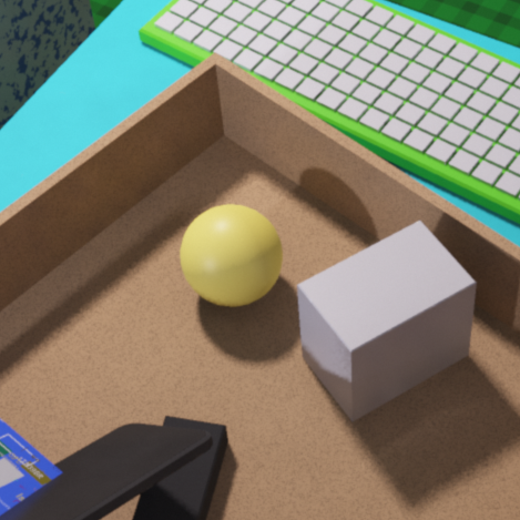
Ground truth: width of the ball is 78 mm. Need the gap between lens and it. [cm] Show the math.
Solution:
Physical size: about 7.8 cm (from the question)
Edge pixels: (181, 255), (282, 255)
Size in pixels = 282 - 181 = 101 px
Focal length: about 1350 px
Distance = focal length * physical size / size in pixels = 1350 * 7.8 / 101 = 104.3 cm
